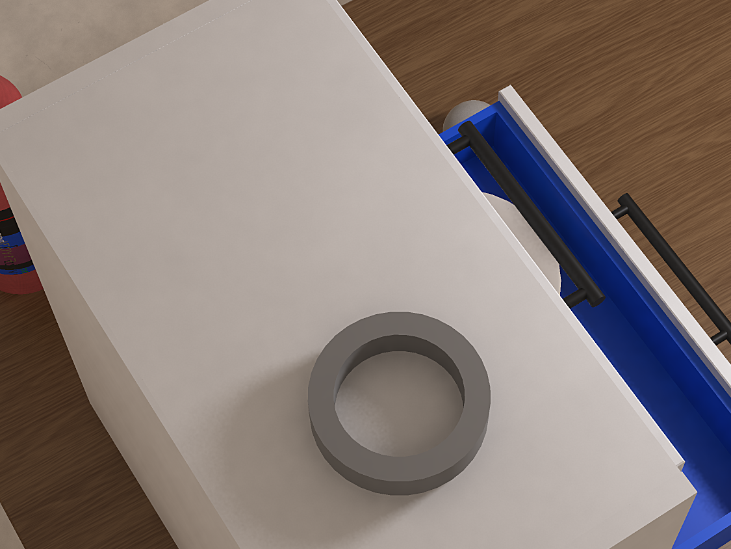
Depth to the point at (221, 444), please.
105.1cm
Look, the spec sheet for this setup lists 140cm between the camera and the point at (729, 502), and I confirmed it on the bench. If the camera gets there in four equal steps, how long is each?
35cm
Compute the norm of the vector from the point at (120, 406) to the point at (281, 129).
25.5cm
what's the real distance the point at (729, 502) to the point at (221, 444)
51.4cm
